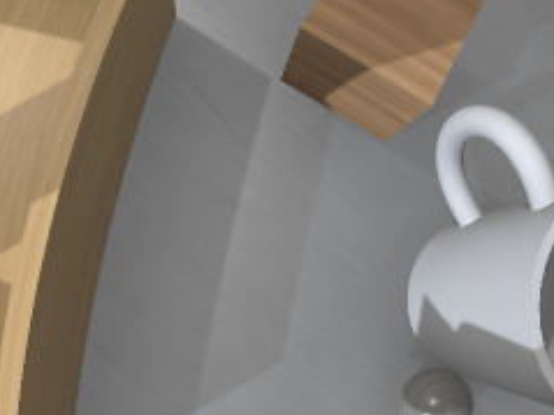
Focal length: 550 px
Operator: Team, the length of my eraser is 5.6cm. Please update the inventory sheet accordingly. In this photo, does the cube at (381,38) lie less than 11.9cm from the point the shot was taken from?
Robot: no
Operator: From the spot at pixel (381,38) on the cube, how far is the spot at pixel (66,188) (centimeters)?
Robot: 10.4
